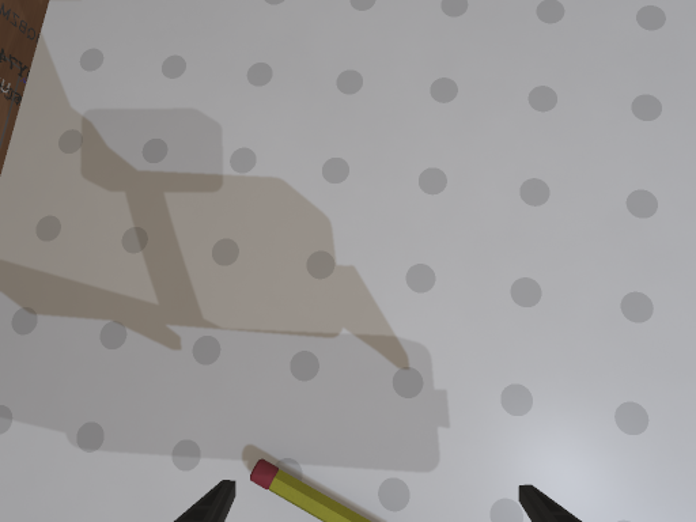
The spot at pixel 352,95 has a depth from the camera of 23.3 centimeters.
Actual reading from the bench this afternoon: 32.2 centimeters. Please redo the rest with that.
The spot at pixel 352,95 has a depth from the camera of 32.2 centimeters.
